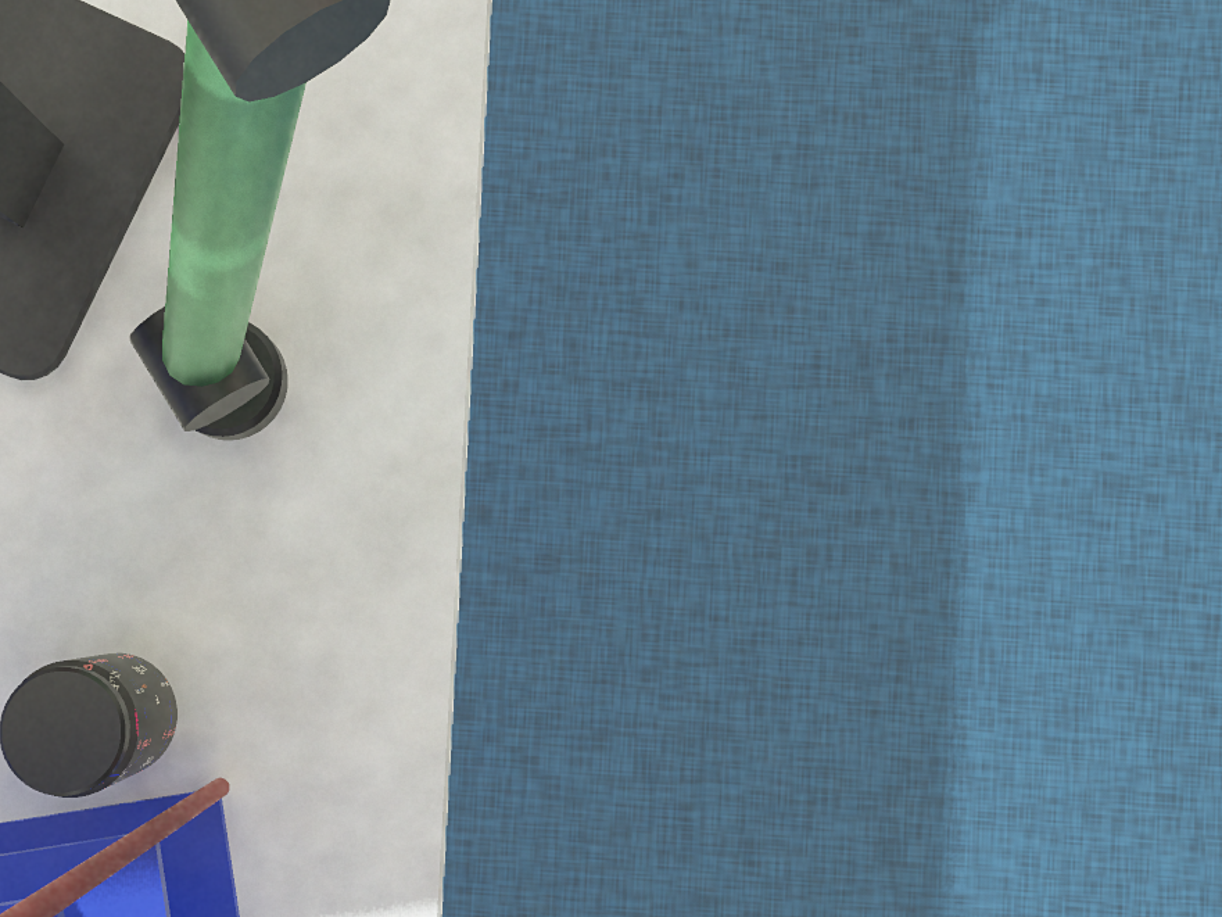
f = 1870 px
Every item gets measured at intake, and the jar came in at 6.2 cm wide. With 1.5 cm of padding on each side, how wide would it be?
That comes to 9.2 cm.
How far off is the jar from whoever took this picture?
The range from the camera to the jar is 86.8 cm.
